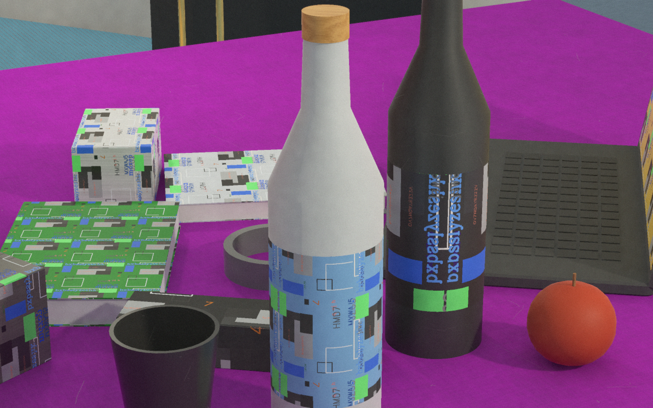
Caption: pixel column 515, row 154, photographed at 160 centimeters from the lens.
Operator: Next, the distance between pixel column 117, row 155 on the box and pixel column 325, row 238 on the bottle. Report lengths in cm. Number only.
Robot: 52
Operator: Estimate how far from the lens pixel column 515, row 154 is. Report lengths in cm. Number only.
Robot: 160
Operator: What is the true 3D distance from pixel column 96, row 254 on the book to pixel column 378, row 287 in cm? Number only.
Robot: 37.5
